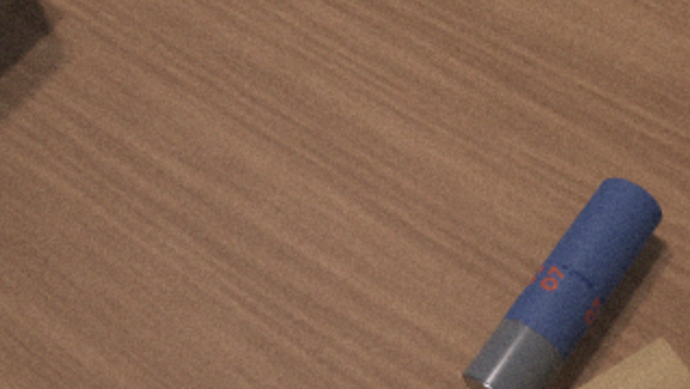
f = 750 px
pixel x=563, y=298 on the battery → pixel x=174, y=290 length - 8.1 centimeters
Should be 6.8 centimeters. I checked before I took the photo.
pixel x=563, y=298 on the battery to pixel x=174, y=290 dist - 6.8 centimeters
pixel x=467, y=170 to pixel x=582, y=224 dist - 2.8 centimeters
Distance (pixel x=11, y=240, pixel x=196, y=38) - 5.4 centimeters
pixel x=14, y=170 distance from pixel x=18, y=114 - 1.4 centimeters
